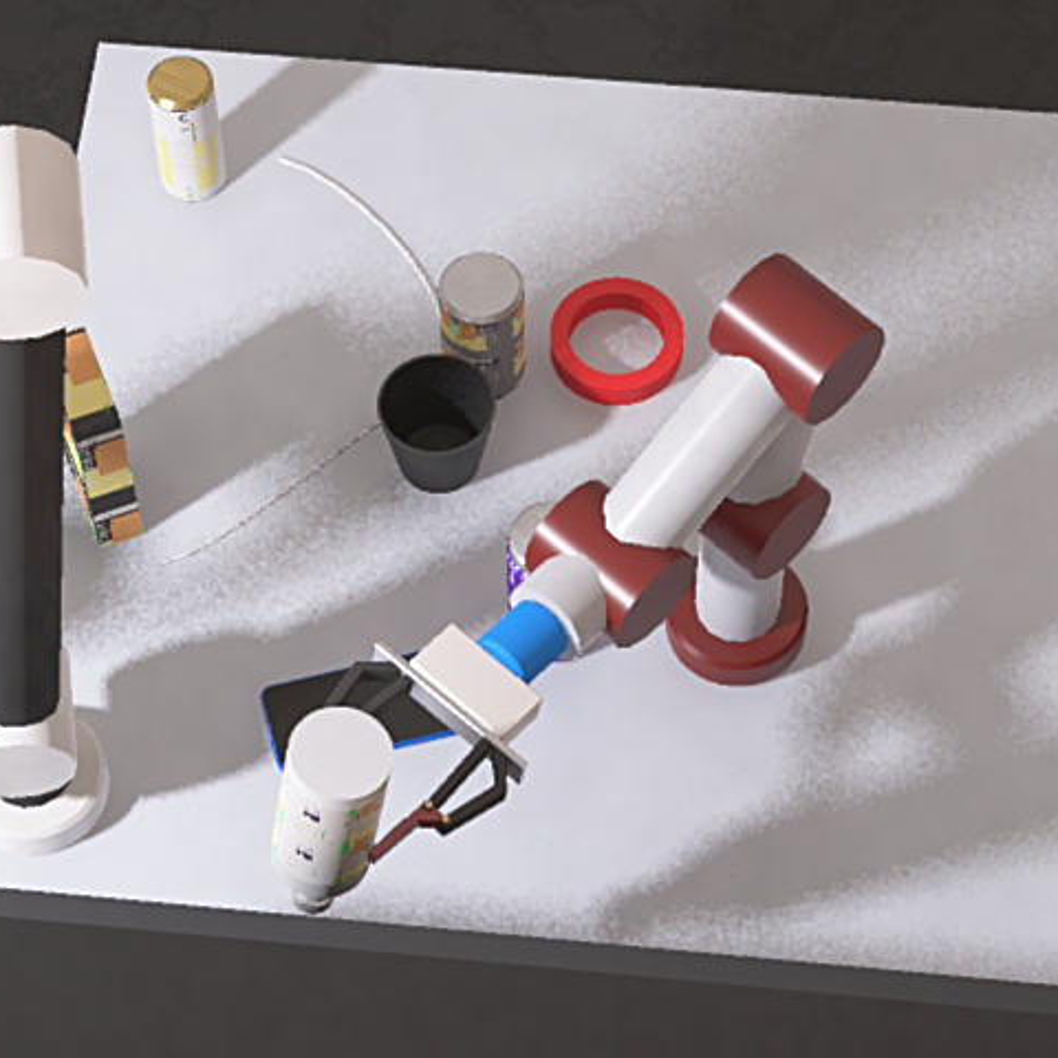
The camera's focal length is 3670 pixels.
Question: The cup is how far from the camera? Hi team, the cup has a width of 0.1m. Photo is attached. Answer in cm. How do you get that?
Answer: Actual span ~ 10.0 cm (your figure)
Edge pixels: (382, 423), (490, 423)
Span in the image = 490 - 382 = 108 px
Depth = focal length * actual span / span in the image = 3670 * 10.0 / 108 = 339.8 cm
